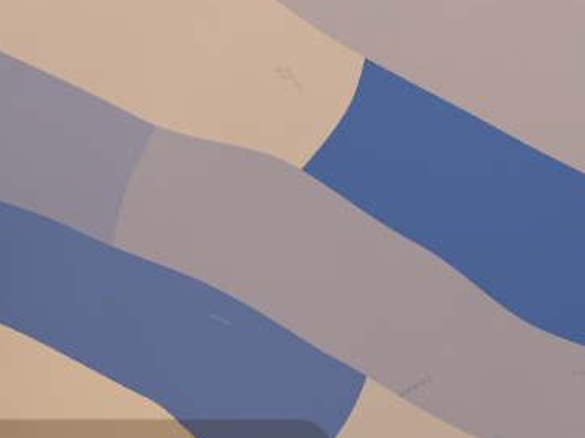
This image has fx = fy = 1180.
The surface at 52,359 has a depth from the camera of 18 cm.
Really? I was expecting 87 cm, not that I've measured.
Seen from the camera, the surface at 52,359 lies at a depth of 18 cm.
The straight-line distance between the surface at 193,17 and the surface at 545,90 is 5 cm.
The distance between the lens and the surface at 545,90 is 17 cm.
